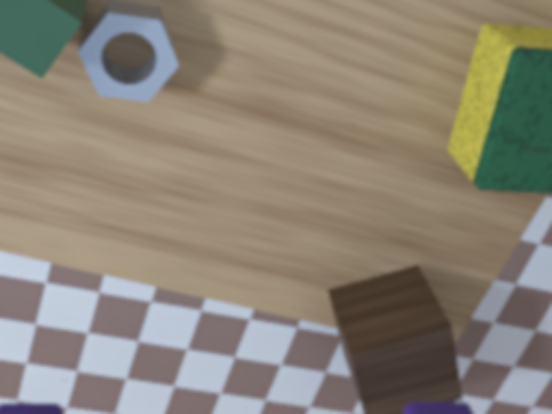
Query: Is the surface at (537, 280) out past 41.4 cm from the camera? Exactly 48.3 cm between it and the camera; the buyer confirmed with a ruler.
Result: yes
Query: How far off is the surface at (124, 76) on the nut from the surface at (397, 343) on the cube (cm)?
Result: 20.1
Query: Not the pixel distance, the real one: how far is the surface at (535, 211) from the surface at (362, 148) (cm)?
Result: 11.7
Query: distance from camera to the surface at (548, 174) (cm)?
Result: 38.7
